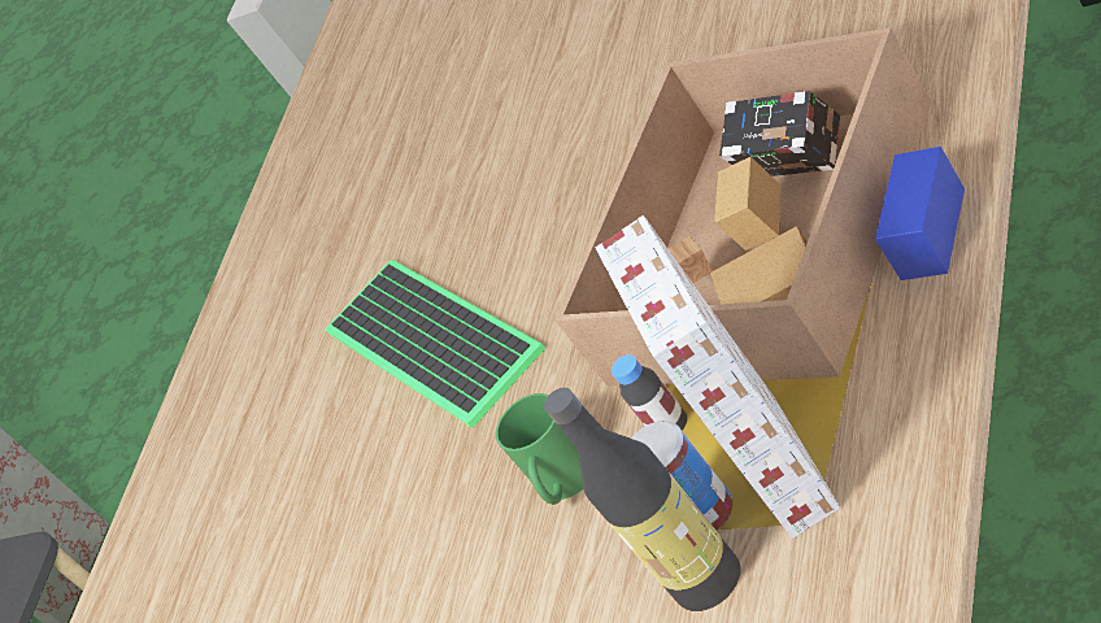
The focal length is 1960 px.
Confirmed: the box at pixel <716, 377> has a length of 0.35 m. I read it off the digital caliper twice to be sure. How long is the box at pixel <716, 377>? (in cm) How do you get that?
Physical size = 35.0 cm (from the question)
So the length is 35.0 cm.
